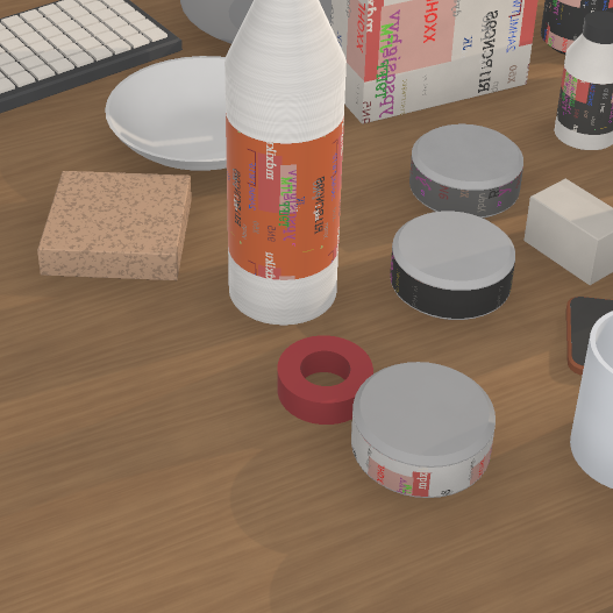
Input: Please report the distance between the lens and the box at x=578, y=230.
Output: The depth of the box at x=578, y=230 is 36.2 inches.
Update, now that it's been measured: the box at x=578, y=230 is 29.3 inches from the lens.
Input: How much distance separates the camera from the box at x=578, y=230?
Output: The box at x=578, y=230 sits 29.3 inches from the camera.
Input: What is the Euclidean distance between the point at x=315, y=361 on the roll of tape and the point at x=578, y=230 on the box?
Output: A straight line from the point at x=315, y=361 on the roll of tape to the point at x=578, y=230 on the box would be 6.8 inches long.
